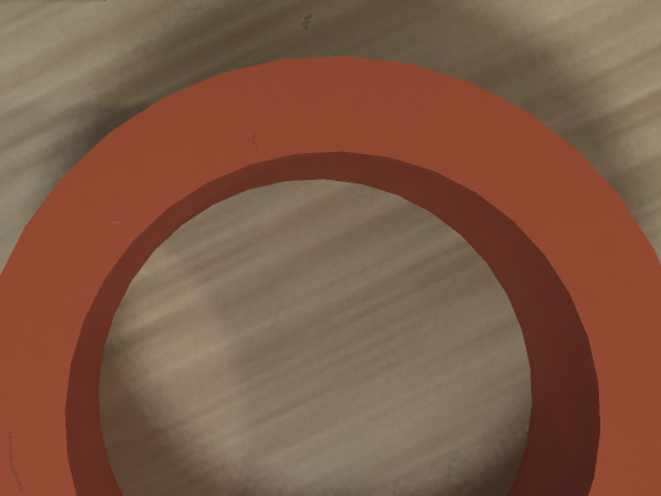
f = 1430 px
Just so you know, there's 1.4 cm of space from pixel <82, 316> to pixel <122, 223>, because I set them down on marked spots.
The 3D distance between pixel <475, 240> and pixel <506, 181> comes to 3.9 cm.
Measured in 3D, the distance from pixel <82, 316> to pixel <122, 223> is 1.4 cm.
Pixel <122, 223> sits 19.6 cm from the camera.
